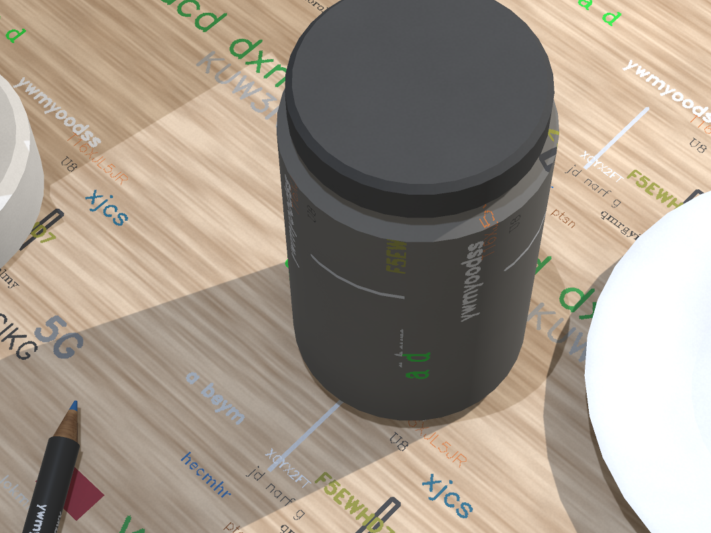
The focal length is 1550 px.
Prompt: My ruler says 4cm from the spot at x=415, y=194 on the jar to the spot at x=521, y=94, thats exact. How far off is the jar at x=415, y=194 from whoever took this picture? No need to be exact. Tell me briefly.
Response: It's 38cm away.

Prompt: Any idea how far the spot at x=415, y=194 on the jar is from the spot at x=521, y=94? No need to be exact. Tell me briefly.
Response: 4cm, going by the figure you gave.

